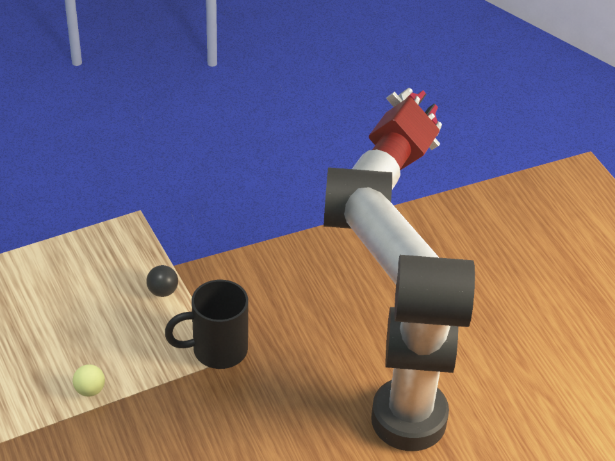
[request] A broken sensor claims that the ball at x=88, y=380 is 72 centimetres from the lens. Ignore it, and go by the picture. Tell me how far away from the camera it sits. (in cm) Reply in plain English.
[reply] About 156 centimetres.
